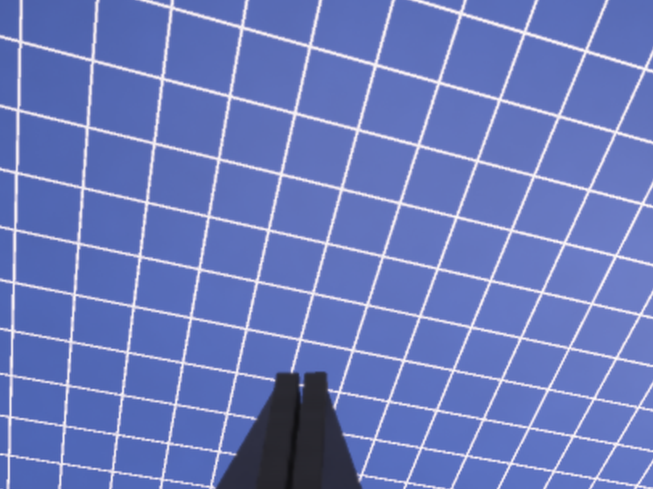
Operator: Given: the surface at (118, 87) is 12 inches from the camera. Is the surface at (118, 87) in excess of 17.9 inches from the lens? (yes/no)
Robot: no
